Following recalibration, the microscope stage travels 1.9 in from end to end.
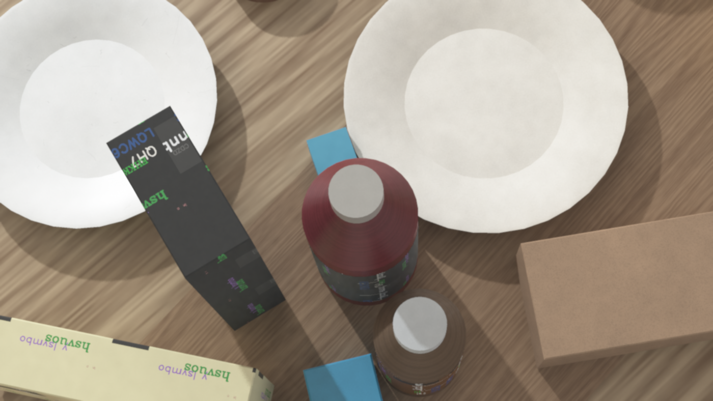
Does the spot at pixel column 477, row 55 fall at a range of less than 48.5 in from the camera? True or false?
true

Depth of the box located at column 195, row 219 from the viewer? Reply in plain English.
Roughly 25.5 in.

